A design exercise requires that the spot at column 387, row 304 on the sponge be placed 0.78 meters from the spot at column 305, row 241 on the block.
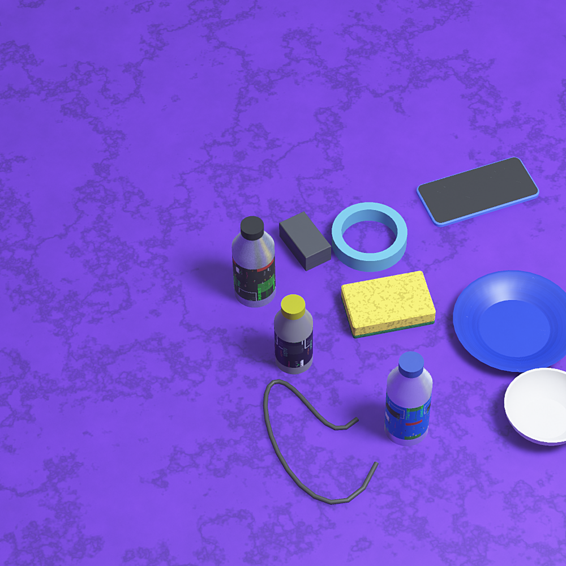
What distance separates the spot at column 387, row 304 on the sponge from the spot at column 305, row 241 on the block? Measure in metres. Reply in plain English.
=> Around 0.15 meters.
